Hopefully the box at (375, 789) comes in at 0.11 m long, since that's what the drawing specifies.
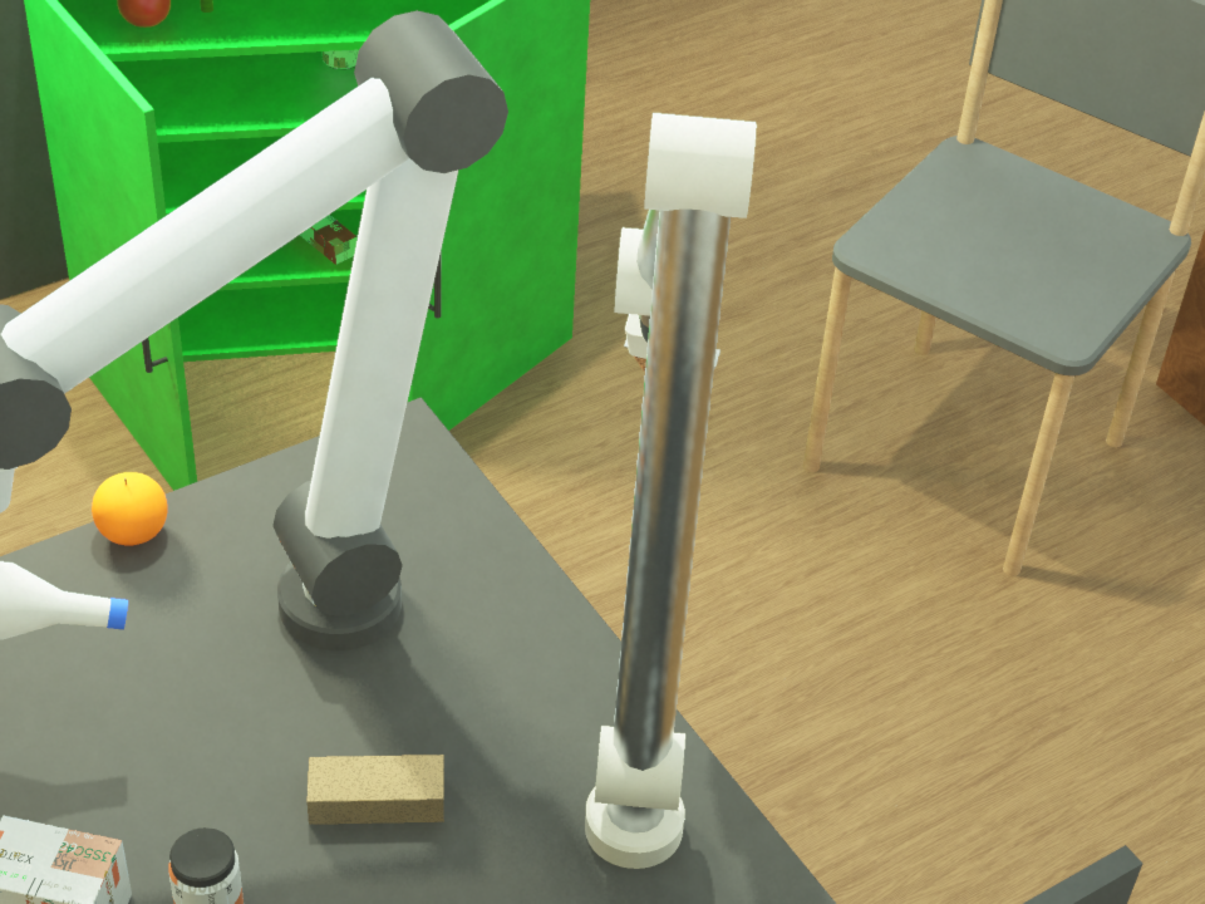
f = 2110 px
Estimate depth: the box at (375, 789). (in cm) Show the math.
Real size ≈ 13.6 cm
Edge pixels: (307, 790), (443, 788)
Size in pixels = √((443 - 307)² + (790 - 788)²) = 136 px
Depth = focal length · real size / size in pixels = 2110 · 13.6 / 136 = 211.0 cm
